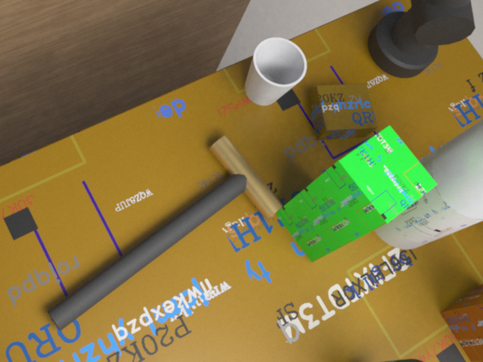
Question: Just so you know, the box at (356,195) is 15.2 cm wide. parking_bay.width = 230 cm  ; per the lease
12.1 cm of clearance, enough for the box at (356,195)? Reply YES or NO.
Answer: NO

